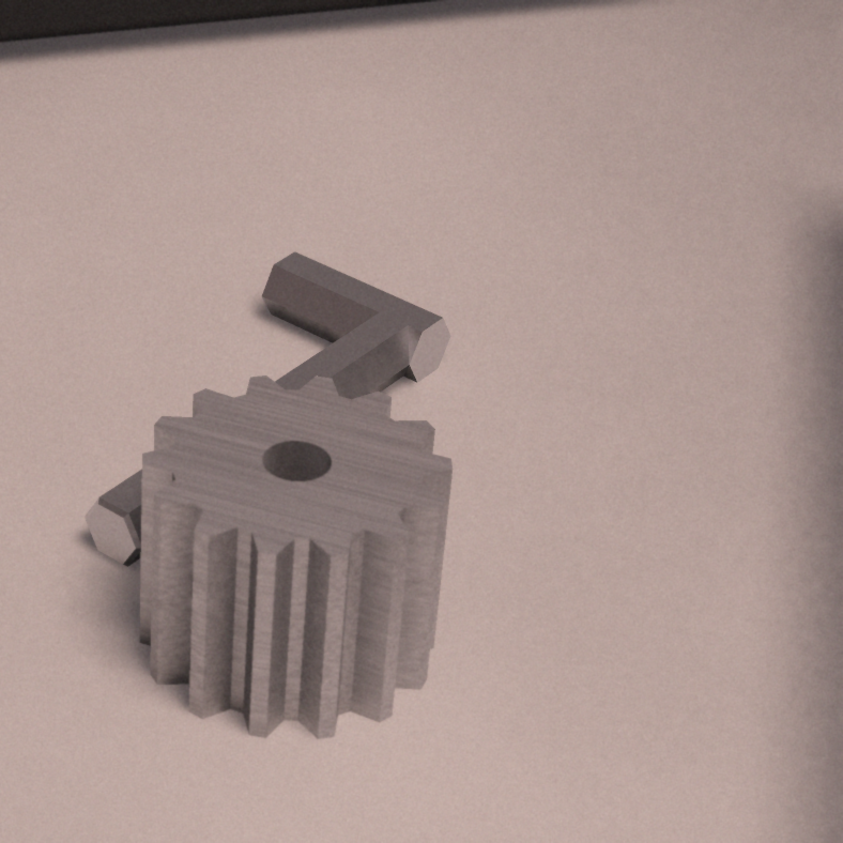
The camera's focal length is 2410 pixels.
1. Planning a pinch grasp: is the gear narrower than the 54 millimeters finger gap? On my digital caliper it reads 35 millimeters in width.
yes
